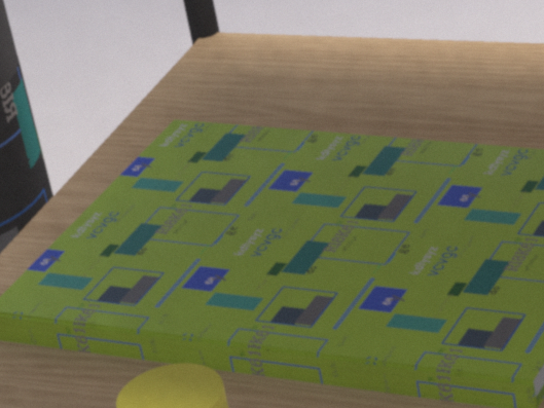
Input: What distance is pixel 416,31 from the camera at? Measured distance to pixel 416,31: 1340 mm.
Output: 1340 mm.
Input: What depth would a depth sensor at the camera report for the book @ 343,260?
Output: 749 mm.
